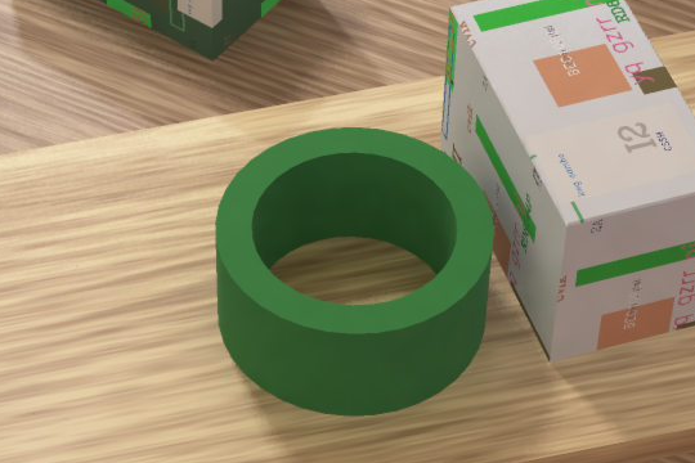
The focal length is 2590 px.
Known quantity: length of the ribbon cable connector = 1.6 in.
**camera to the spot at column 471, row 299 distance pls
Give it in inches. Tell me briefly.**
Depth: 37.3 in.

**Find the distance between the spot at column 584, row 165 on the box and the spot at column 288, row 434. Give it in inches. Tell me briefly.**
Roughly 5.8 in.

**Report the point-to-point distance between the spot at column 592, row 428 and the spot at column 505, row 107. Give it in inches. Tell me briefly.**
Straight line: 4.8 in.

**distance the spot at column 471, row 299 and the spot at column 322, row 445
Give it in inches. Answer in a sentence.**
I get 3 in.

